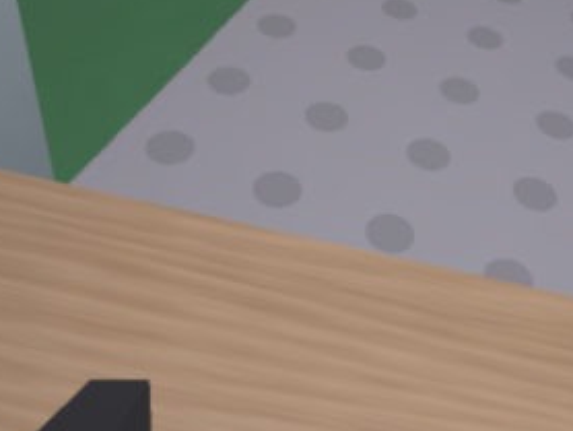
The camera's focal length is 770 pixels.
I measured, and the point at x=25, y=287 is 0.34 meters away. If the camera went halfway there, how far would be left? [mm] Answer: 170 mm
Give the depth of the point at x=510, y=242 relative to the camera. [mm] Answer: approx. 367 mm
